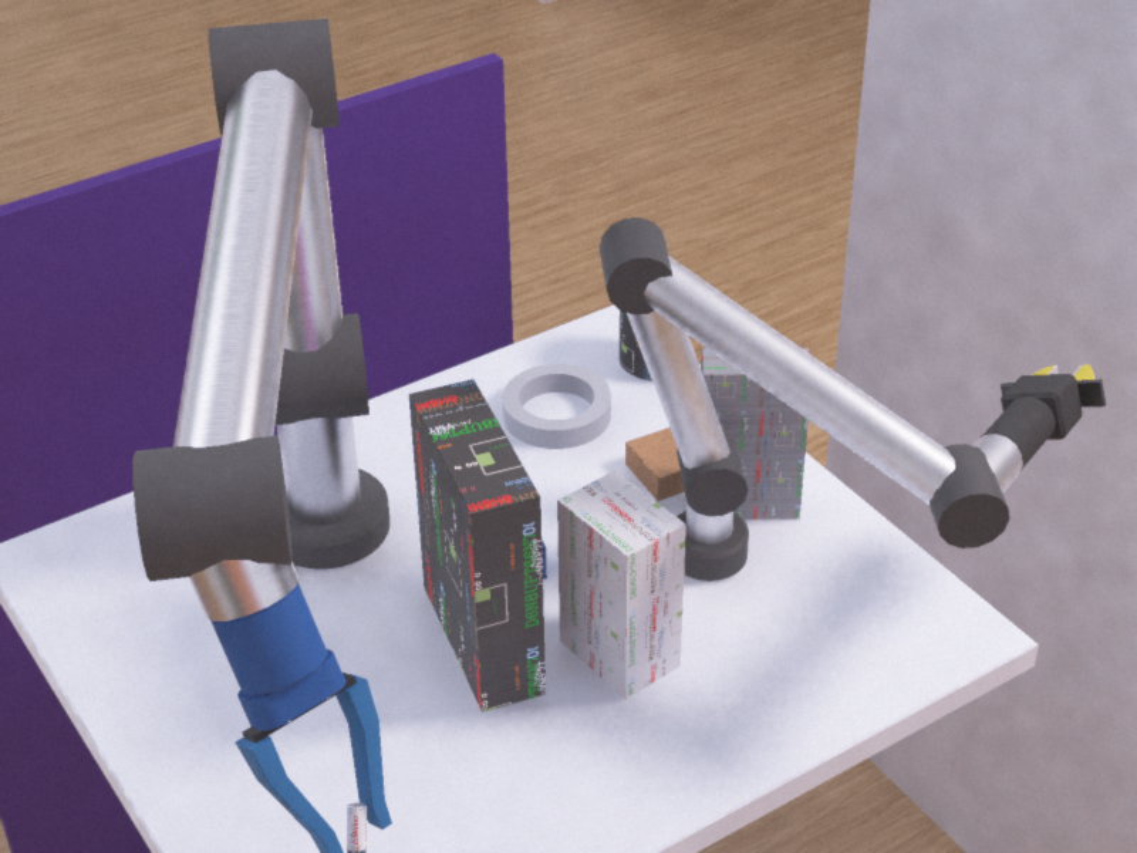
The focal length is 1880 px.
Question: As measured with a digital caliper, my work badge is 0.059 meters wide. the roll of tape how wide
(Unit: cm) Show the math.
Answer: Distance ≈ 187.1 cm
Edge pixels: (503, 406), (610, 406)
Apparent size = 610 − 503 = 107 px
Physical size = distance × apparent size ÷ focal length = 187.1 × 107 ÷ 1880 = 10.6 cm
